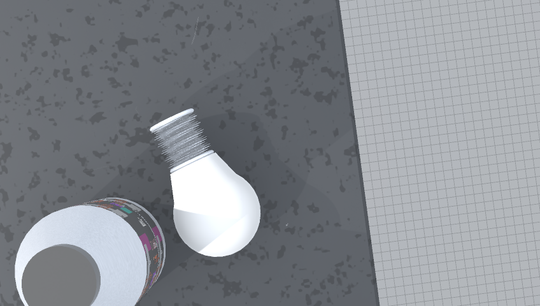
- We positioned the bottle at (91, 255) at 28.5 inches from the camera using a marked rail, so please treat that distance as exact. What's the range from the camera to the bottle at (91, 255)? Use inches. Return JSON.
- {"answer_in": 28.5}
